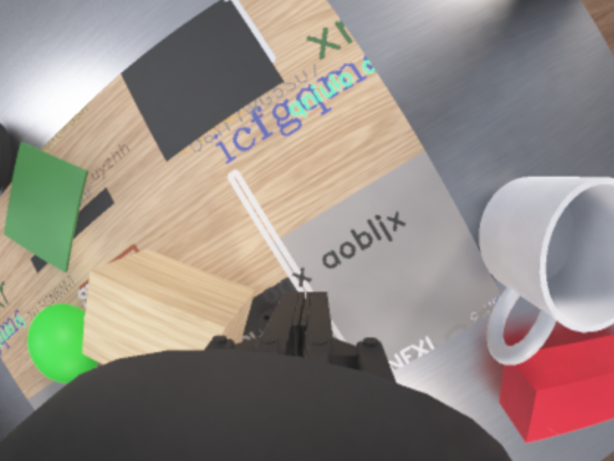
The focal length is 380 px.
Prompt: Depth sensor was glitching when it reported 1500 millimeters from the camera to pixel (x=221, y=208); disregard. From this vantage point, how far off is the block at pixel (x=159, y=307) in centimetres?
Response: 17.1 centimeters

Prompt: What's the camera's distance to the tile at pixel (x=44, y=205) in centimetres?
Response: 23.8 centimeters

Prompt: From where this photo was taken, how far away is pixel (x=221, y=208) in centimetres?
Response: 22.9 centimeters

